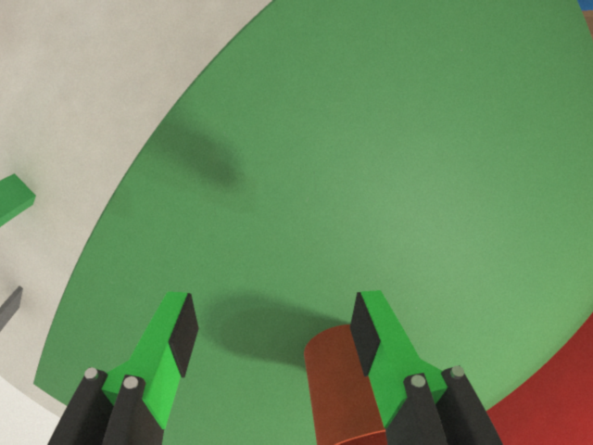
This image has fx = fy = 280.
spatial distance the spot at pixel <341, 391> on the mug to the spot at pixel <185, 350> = 0.131 metres
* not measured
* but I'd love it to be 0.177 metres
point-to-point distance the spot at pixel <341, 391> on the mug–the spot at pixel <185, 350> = 0.131 metres
